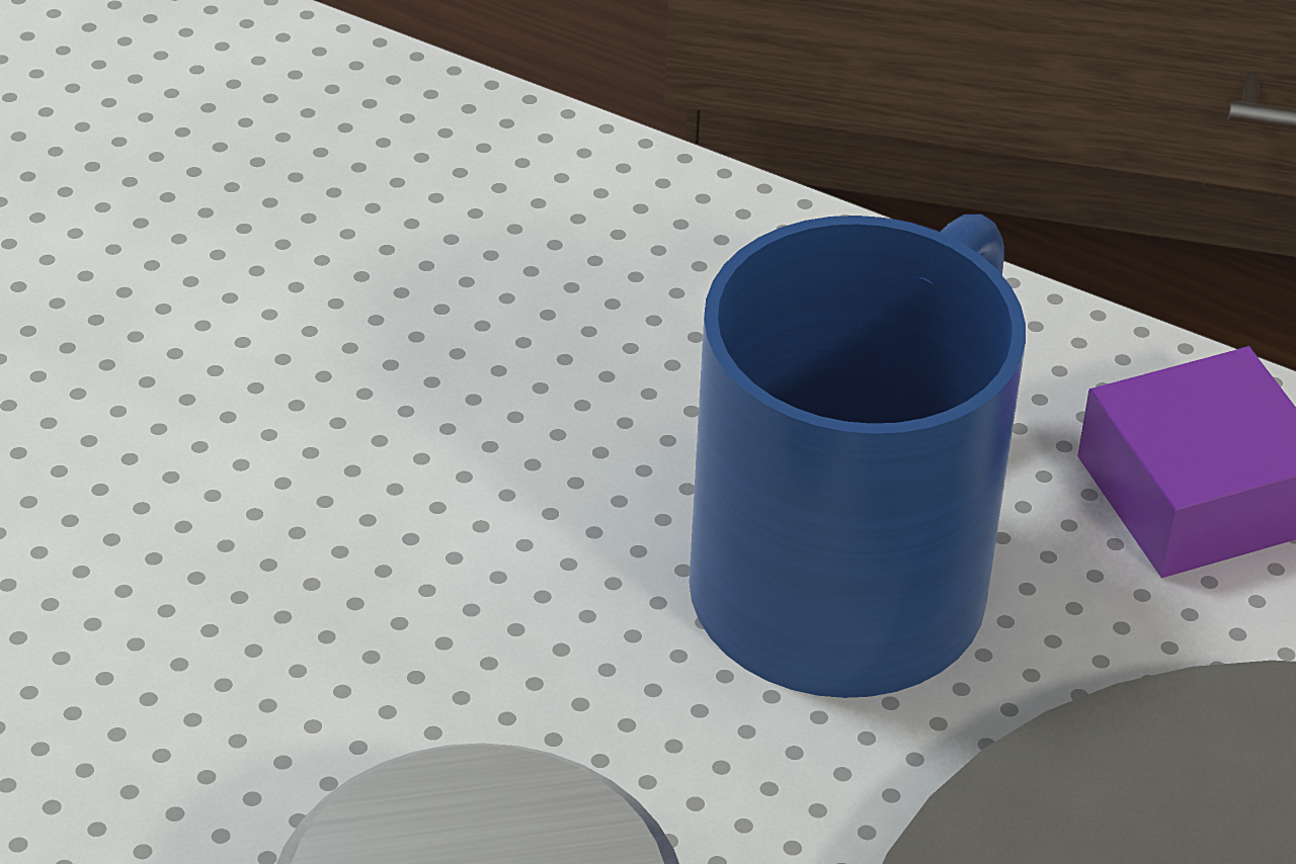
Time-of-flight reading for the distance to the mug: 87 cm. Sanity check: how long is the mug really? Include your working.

Distance ≈ 87.0 cm (your figure)
Edge pixels: (843, 697), (870, 216)
Size in the image = √((870 − 843)² + (697 − 216)²) = 482 px
Focal length ≈ 3320 px
Physical size = distance × size in the image ÷ focal length = 87.0 × 482 ÷ 3320 = 12.6 cm
